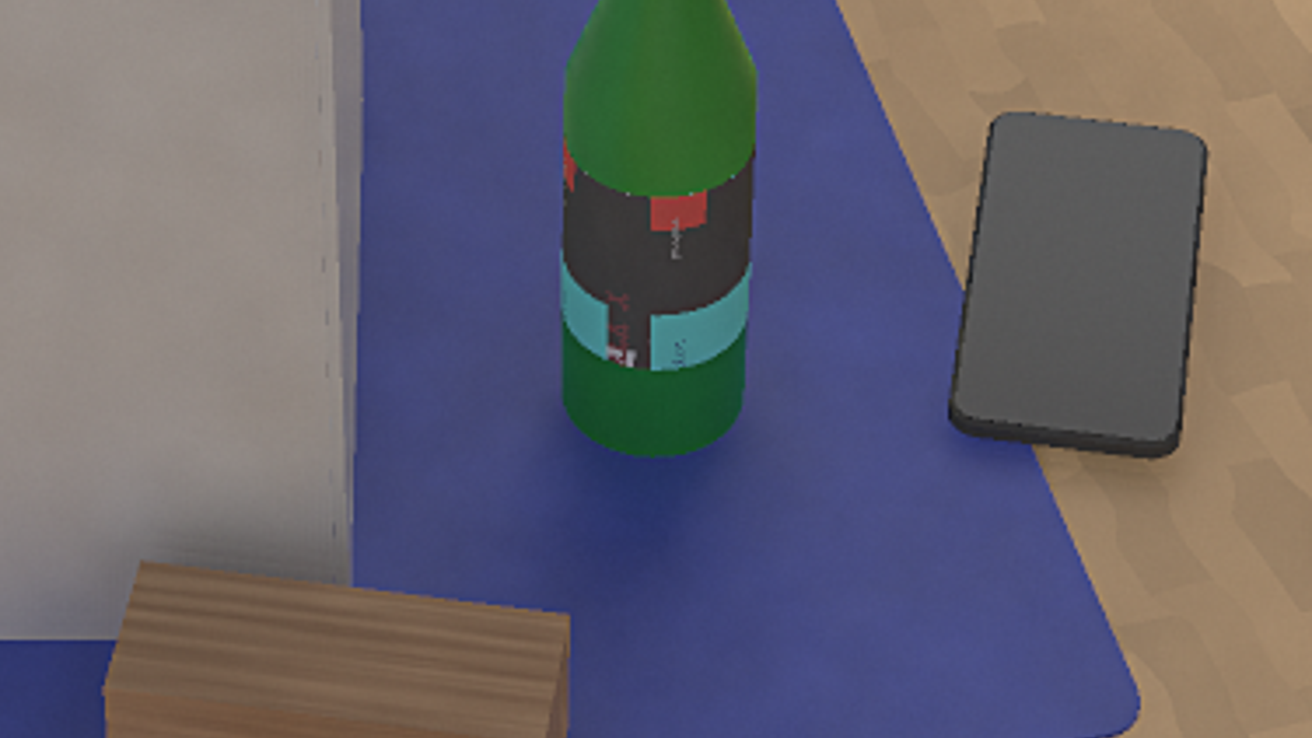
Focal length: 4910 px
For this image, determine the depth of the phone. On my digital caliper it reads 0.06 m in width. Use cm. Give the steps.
Physical span ≈ 6.0 cm (your figure)
Opposite edges: (971, 271), (1190, 297)
Span in pixels = sqrt((1190 - 971)^2 + (297 - 271)^2) = 221 px
Depth = focal length * physical span / span in pixels = 4910 * 6.0 / 221 = 133.3 cm
